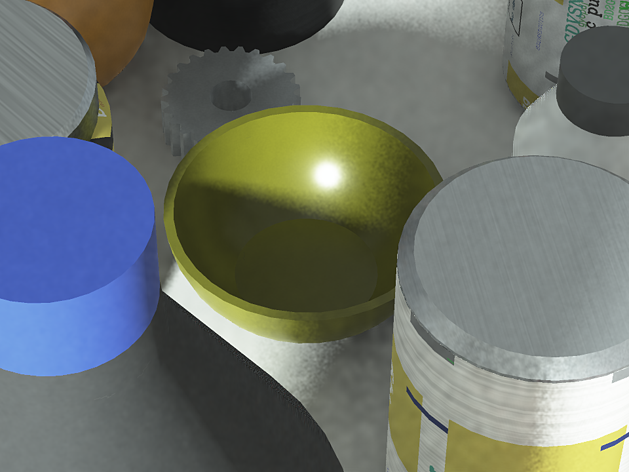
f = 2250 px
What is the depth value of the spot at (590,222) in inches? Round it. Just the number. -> 22
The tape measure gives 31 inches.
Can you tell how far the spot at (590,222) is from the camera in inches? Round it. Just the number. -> 31
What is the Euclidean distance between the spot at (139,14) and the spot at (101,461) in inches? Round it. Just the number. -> 23
